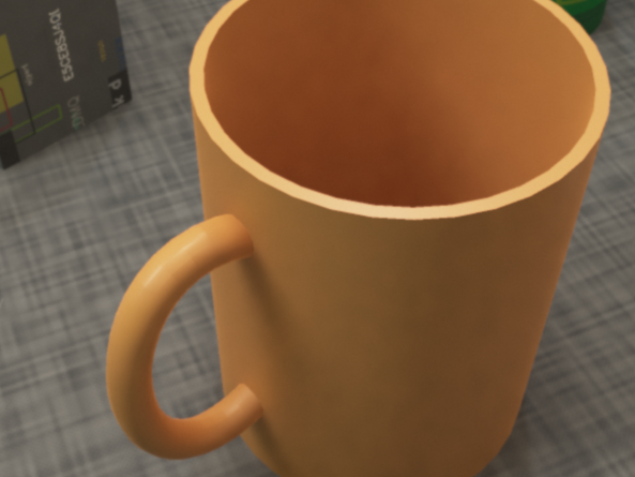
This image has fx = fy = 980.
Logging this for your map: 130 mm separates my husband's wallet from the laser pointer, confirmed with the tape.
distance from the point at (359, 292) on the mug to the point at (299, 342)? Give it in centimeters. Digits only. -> 2.7
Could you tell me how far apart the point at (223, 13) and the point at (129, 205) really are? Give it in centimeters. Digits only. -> 13.1
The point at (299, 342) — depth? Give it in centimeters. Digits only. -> 22
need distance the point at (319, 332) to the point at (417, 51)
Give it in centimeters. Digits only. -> 8.8
